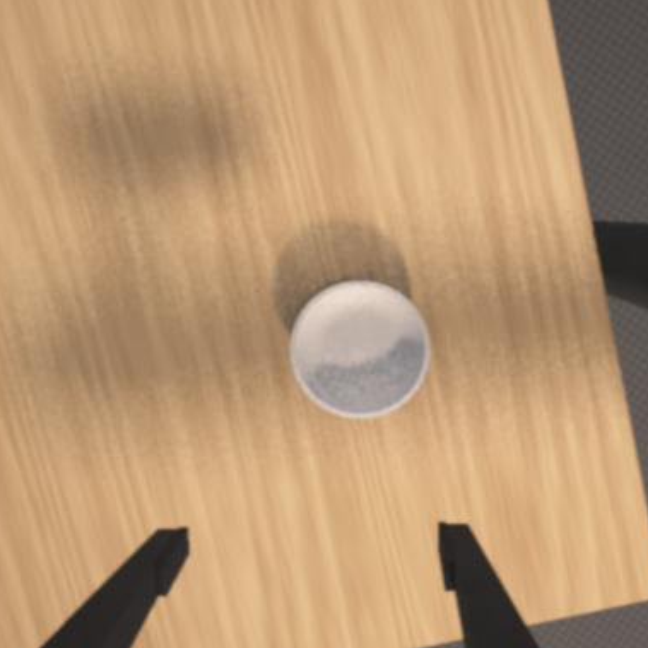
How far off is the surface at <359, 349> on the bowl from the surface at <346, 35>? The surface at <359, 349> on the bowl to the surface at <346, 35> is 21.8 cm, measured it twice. 21.8 cm, going by the figure you gave.
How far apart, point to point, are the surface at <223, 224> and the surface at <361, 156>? 10.9 cm
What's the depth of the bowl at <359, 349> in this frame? 47 cm.
